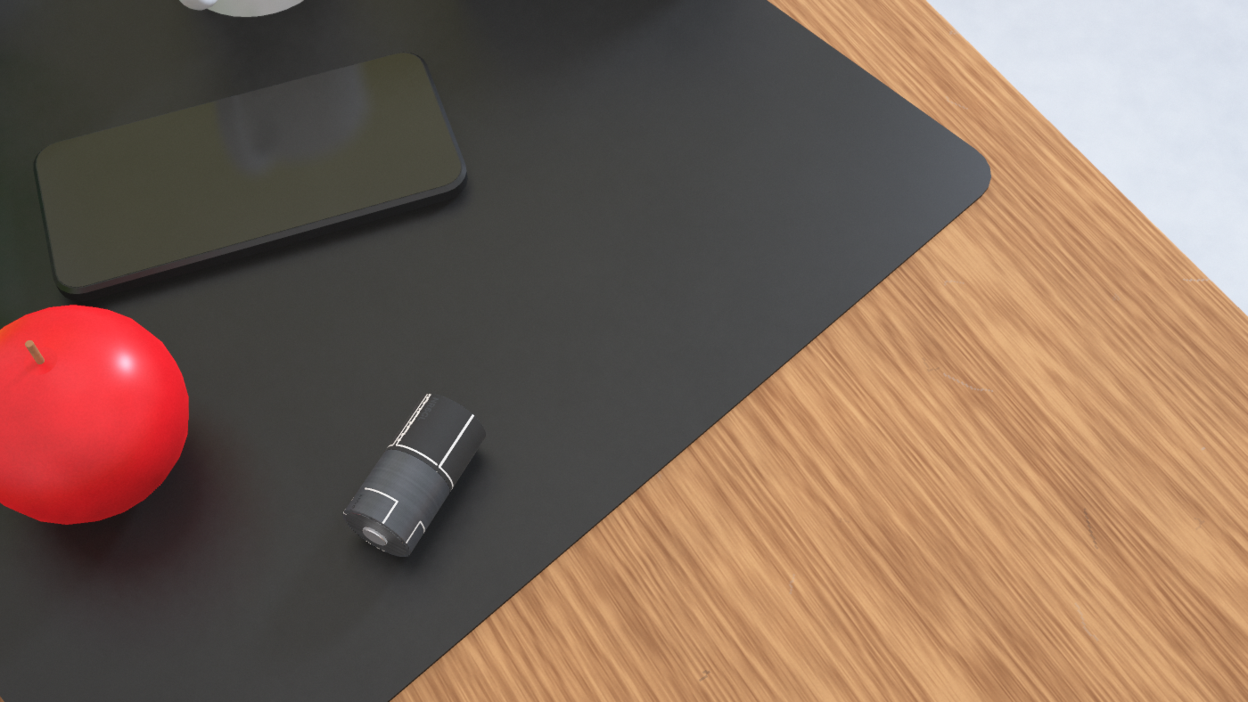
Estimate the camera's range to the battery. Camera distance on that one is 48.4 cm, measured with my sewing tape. 48.4 cm.
